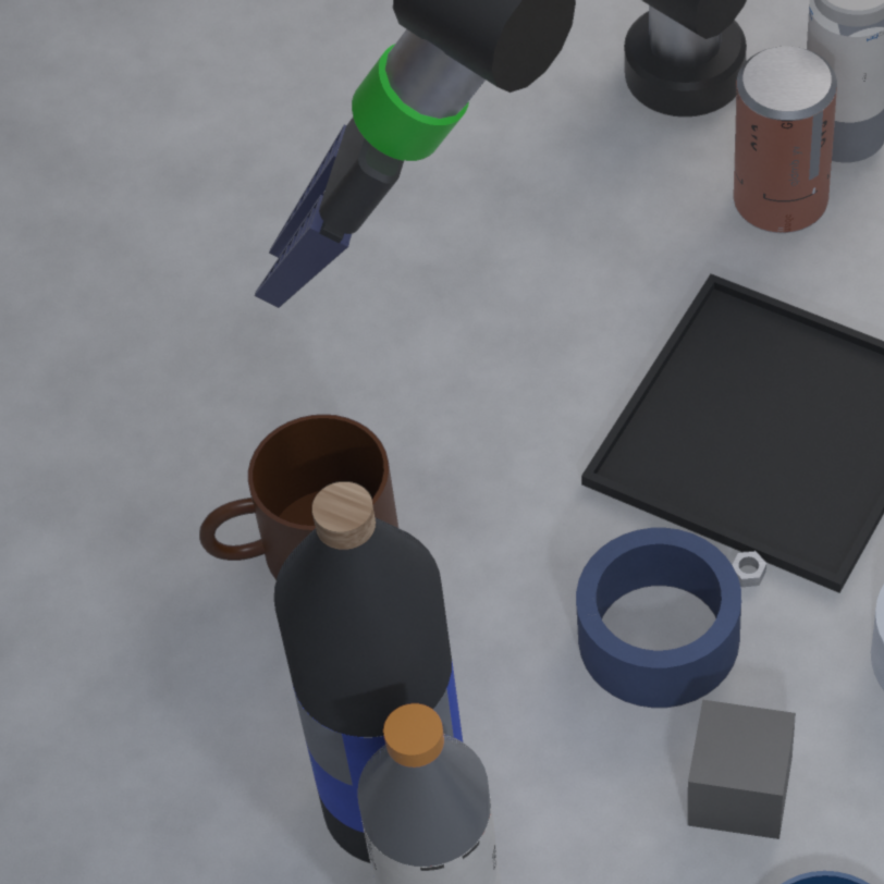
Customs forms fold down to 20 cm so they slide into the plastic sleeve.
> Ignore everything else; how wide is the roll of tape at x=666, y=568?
10 cm
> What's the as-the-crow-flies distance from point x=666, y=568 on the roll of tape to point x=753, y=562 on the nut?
6 cm
